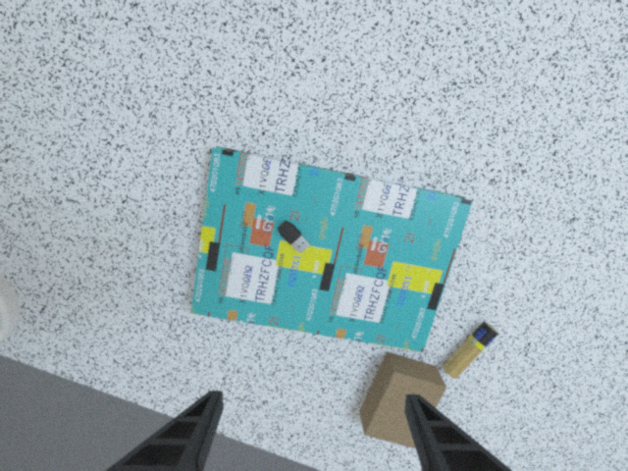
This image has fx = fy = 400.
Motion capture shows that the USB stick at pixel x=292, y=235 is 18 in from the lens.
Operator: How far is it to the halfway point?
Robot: 9 in
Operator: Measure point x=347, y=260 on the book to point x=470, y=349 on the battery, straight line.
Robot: 8.2 in
